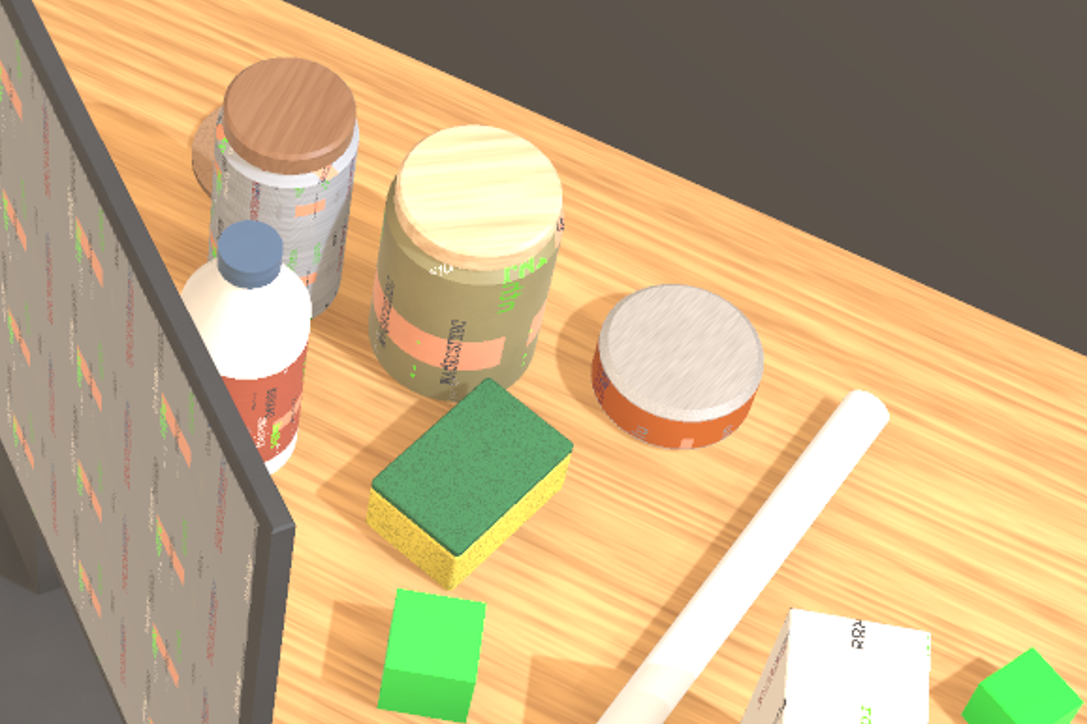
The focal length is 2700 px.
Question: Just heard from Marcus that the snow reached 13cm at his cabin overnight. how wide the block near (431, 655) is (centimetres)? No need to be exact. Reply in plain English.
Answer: Roughly 4cm.

